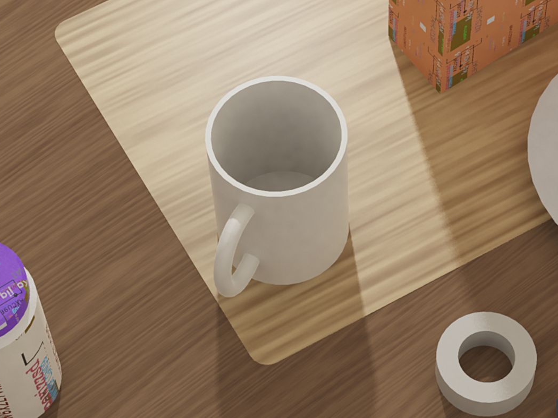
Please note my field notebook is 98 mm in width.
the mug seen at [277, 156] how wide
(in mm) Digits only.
75
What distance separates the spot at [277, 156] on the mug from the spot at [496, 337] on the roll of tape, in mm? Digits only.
170
